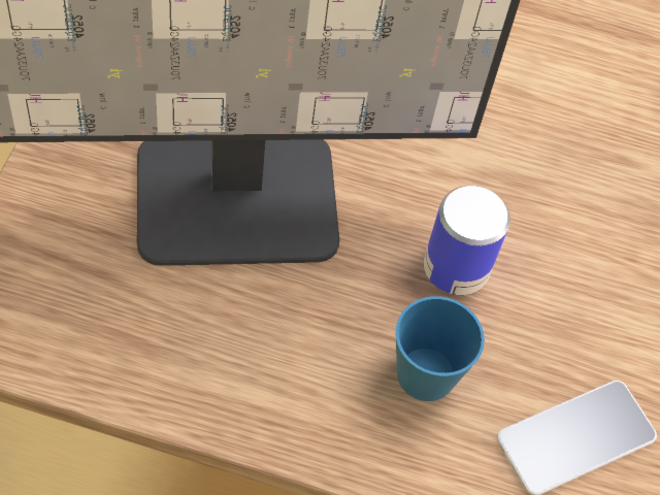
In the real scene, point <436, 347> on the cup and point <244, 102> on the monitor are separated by 32.2 cm, point to point.
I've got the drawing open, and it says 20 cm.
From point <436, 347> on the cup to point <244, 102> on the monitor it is 20 cm.
